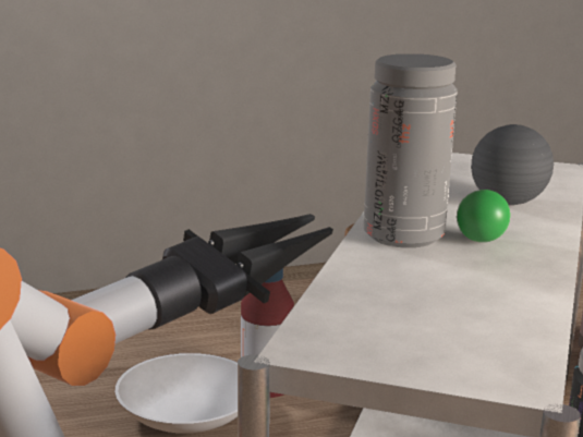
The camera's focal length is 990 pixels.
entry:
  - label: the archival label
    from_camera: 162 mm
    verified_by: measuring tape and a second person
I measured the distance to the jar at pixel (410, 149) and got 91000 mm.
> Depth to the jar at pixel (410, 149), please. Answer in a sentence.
It looks closer to 713 mm, so I'd double-check that 91000 mm.
